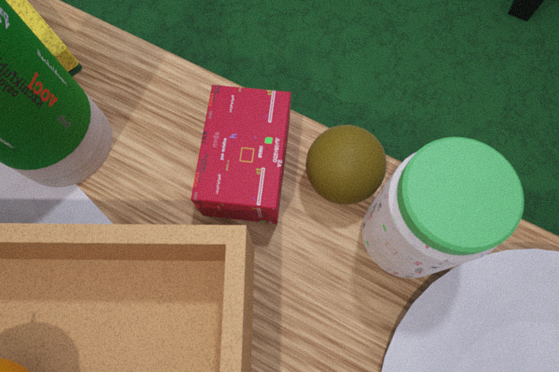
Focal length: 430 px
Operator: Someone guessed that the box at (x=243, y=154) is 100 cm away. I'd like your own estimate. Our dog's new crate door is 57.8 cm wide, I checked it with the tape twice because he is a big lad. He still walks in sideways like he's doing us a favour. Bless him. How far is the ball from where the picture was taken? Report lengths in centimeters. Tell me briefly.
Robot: Roughly 27.8 cm.
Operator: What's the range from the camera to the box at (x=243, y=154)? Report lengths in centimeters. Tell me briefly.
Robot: That's 28.9 cm.
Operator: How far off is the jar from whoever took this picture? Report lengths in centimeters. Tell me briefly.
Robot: It's 21.1 cm away.
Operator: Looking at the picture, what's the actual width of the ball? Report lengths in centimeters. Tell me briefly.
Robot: The ball: about 5.4 cm.
